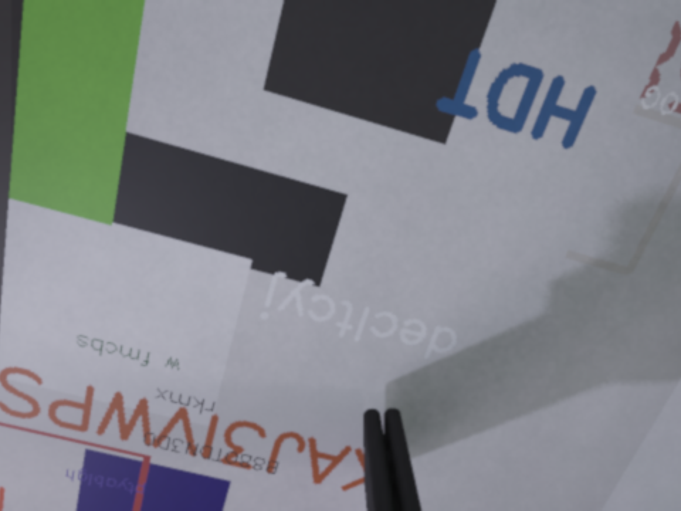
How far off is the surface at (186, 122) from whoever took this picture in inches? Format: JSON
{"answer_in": 3.8}
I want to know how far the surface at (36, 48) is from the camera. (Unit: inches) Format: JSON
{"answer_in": 3.6}
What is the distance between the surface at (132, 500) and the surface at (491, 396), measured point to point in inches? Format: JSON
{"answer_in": 3.6}
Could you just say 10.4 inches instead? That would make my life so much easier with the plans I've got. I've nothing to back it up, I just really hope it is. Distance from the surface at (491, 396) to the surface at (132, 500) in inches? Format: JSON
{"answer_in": 3.6}
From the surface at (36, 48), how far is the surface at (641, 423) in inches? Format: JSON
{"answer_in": 6}
